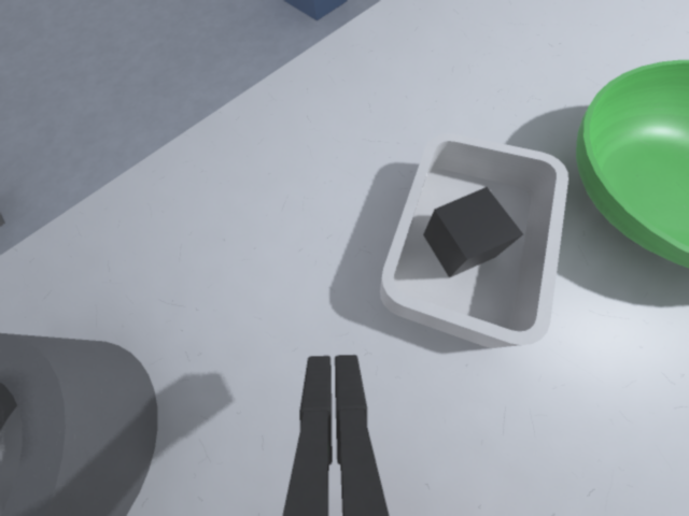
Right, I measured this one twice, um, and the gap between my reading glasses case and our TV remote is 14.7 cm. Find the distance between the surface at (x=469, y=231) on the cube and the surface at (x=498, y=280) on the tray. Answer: Close to 4.2 cm.
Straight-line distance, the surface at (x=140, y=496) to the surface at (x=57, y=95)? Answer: approx 199.5 cm
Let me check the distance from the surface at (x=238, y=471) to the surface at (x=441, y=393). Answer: That's roughly 10.8 cm.
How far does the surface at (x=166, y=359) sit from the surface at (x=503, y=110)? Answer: 28 cm or so.
